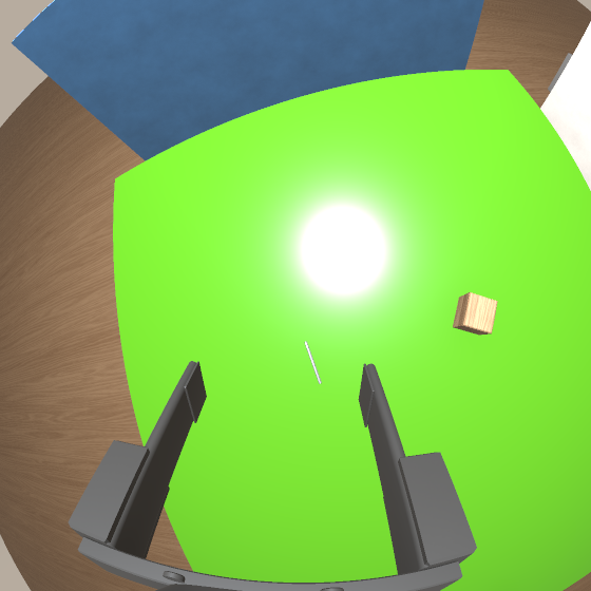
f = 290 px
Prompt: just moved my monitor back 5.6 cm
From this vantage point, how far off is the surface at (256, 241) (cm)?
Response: I'd estimate 35.4 cm.

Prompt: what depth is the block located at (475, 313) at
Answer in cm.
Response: The depth is 25.9 cm.

